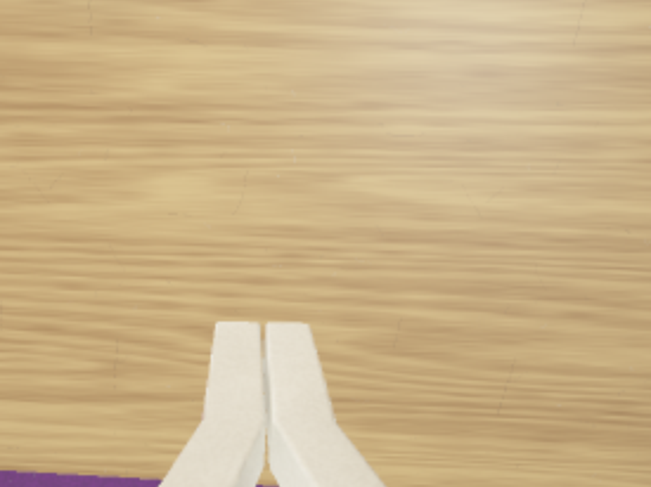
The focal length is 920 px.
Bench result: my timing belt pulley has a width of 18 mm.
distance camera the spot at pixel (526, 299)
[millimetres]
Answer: About 463 mm from the camera.
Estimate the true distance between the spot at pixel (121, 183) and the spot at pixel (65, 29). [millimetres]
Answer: That's roughly 77 mm.
